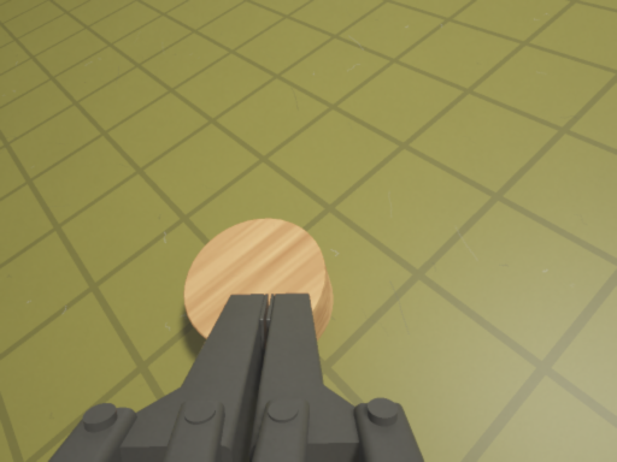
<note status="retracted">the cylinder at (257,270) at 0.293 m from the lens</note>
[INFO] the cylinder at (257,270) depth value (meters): 0.159
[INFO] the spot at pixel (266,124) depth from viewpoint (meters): 0.247
